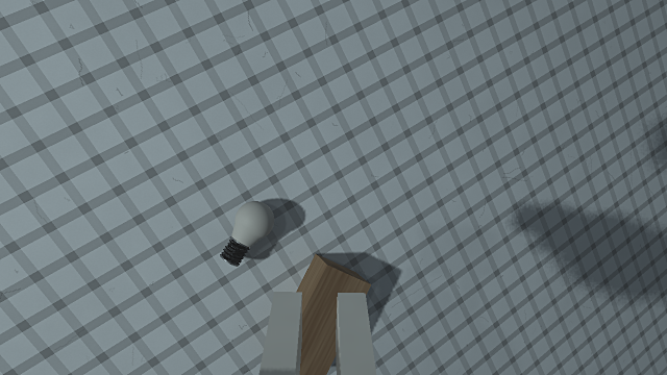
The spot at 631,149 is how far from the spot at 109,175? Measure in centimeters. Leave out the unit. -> 42.7
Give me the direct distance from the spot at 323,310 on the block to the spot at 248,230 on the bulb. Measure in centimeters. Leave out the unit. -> 7
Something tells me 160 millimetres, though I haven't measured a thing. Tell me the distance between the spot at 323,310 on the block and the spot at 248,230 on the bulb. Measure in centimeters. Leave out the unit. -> 7
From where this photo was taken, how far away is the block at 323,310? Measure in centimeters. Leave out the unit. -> 24.2
